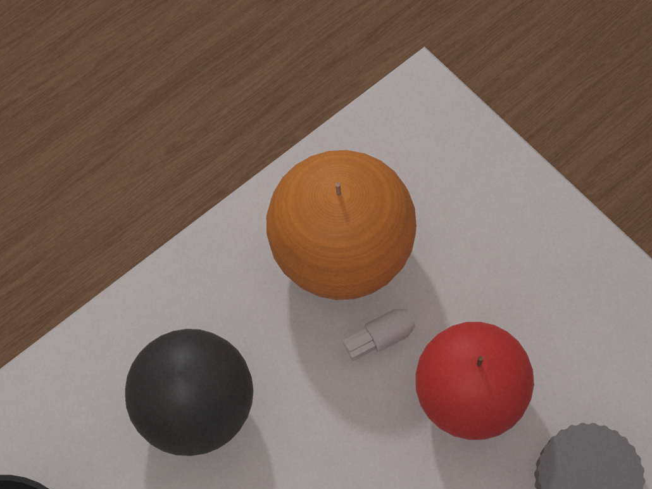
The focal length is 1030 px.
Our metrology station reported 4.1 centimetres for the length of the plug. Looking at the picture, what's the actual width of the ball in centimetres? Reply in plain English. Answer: 6.5 cm wide.
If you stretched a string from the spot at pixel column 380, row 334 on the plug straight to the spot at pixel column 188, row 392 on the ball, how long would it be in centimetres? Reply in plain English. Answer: 11.9 cm
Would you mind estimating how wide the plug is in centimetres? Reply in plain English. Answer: 1.8 cm wide.
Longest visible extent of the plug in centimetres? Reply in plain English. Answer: 4.1 cm.
